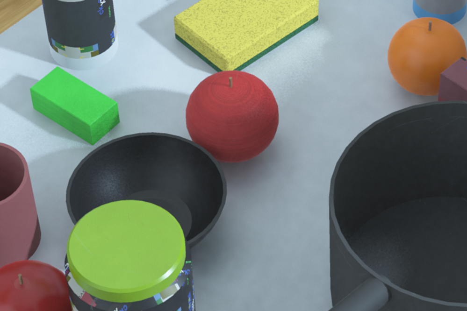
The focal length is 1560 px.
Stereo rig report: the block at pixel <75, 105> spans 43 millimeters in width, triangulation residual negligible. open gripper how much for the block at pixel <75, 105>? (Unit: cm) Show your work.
Real size: about 4.3 cm, as given
Answer: 4.3 cm
